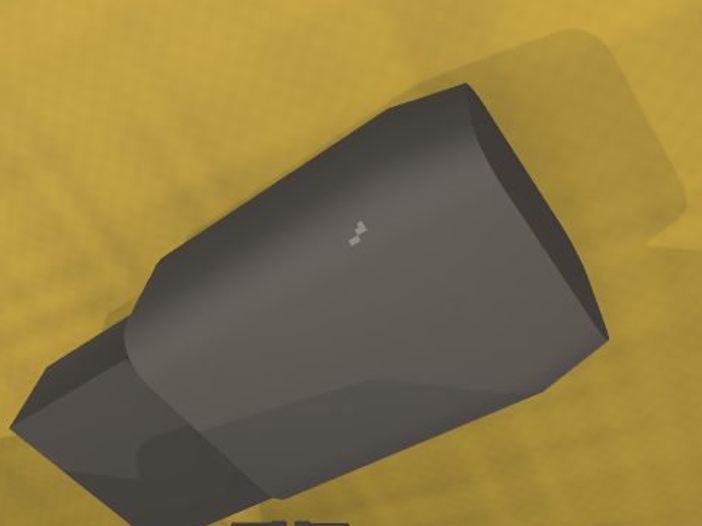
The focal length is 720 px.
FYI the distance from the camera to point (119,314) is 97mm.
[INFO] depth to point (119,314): 97mm
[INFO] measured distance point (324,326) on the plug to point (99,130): 37mm
